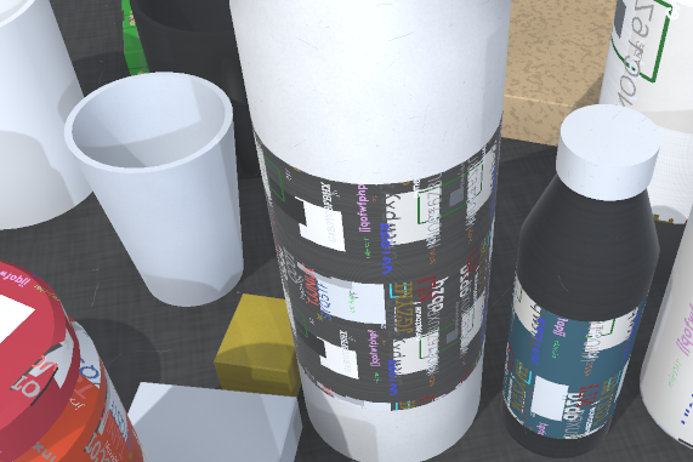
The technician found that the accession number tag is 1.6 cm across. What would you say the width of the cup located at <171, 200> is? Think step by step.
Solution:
Distance from the camera ≈ 35.8 cm
Opposite edges: (111, 220), (234, 150)
Span in pixels = √((234 − 111)² + (220 − 150)²) = 142 px
Focal length ≈ 870 px
Real span = distance from the camera × span in pixels ÷ focal length = 35.8 × 142 ÷ 870 = 5.8 cm
